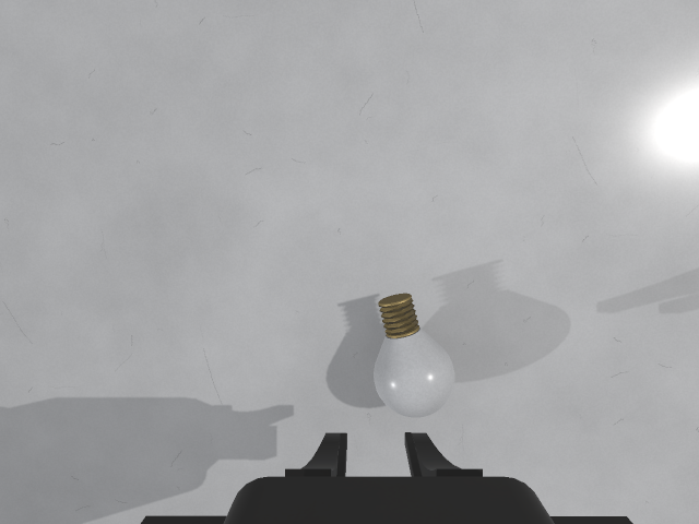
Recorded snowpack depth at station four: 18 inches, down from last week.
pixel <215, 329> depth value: 8 inches
